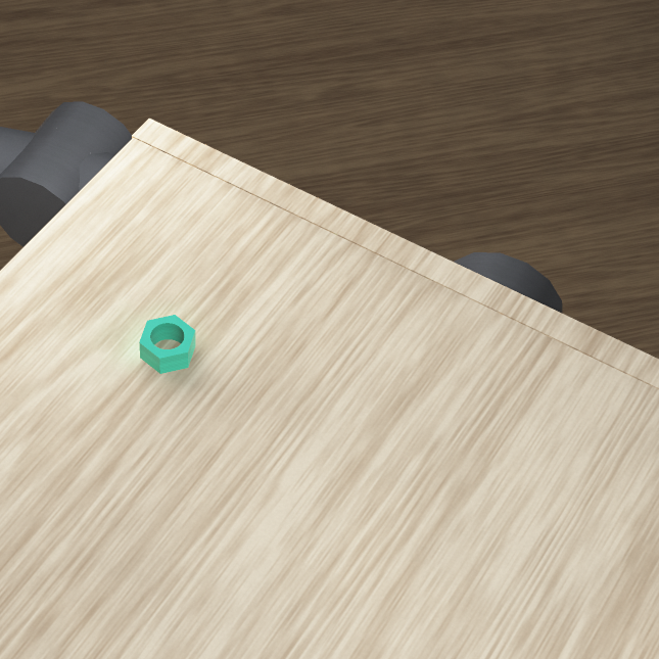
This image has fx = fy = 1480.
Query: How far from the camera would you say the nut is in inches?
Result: 15.1in
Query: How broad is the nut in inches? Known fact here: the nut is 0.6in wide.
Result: 0.6in
